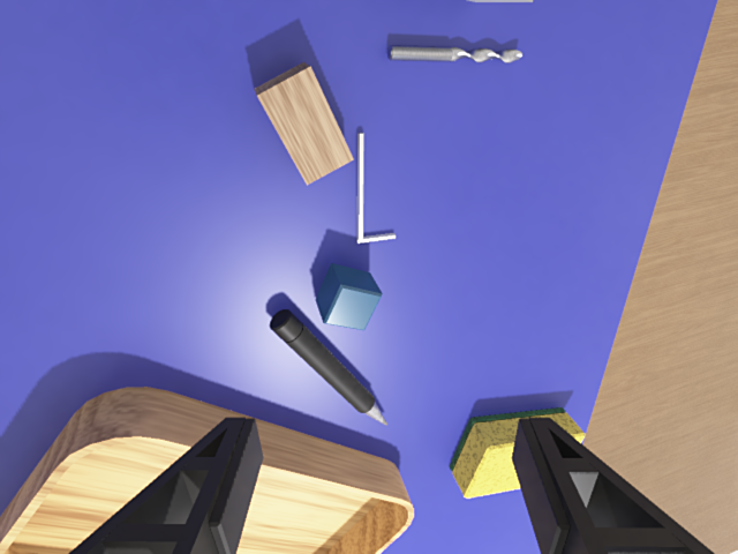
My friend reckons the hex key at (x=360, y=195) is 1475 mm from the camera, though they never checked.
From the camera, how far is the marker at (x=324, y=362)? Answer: ~283 mm
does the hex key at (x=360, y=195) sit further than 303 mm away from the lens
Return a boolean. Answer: false
